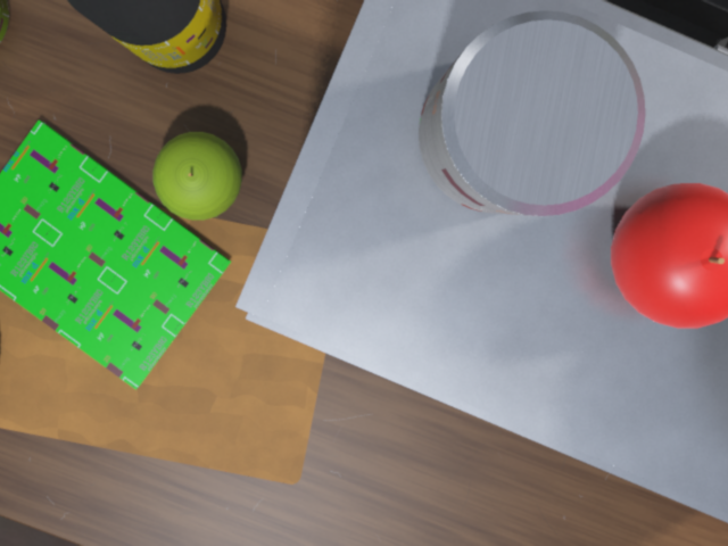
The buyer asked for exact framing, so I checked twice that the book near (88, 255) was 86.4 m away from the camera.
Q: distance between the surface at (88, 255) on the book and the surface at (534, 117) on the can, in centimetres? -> 60.1 centimetres
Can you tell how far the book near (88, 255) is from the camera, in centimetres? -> Roughly 86.4 centimetres. The 86.4 m figure must have the wrong number or unit.
